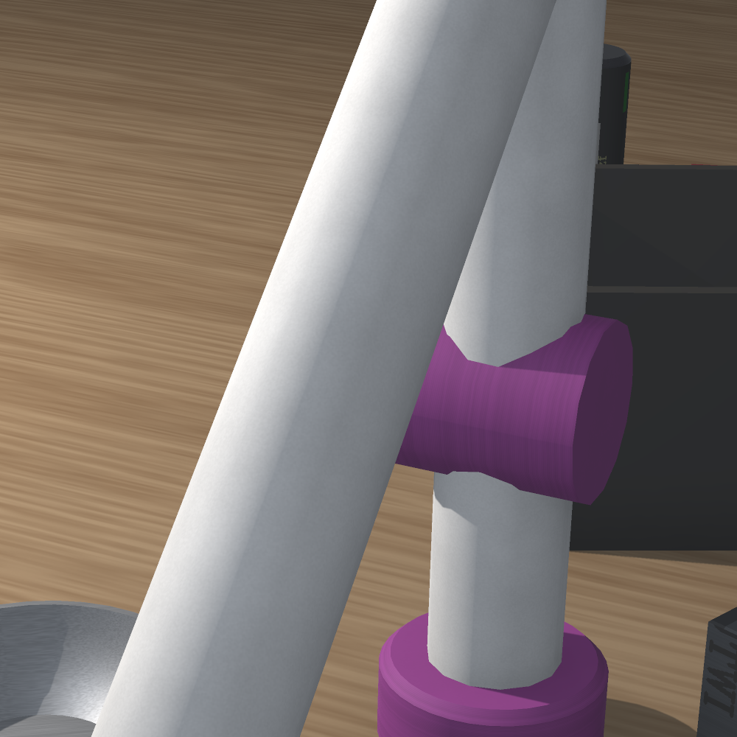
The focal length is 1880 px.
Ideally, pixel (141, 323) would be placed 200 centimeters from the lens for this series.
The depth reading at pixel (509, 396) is 60 centimeters.
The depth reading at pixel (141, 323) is 108 centimeters.
